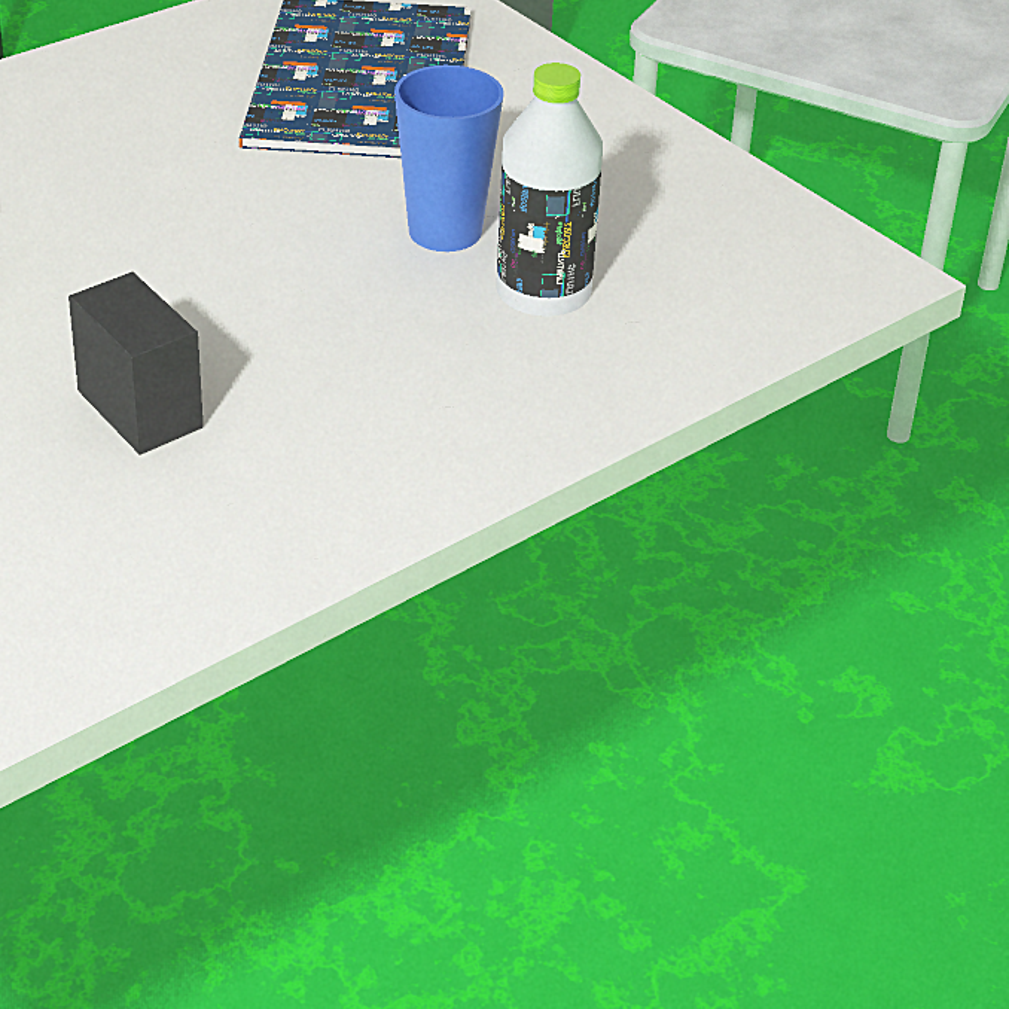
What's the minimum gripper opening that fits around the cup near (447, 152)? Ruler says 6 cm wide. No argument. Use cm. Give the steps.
Physical size = 6.0 cm, as given
There's nothing to calculate: the width is 6.0 cm.
